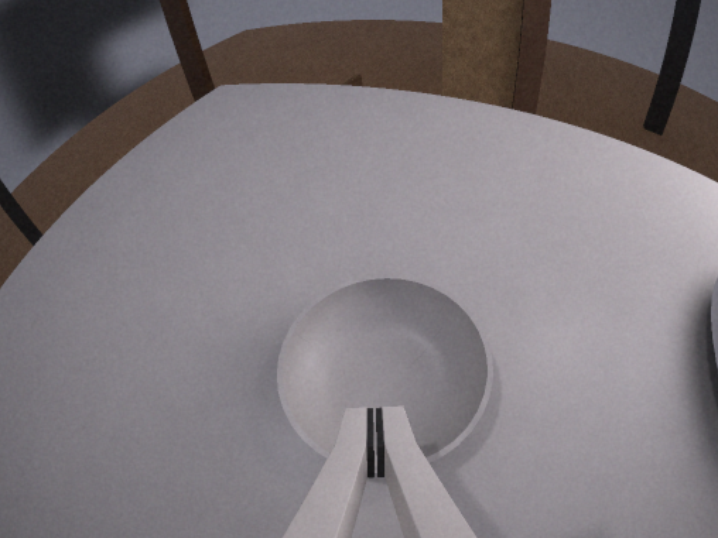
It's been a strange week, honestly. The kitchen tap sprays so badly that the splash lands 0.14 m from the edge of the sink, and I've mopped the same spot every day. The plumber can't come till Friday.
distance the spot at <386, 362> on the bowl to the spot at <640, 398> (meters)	0.169
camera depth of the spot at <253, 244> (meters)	0.274
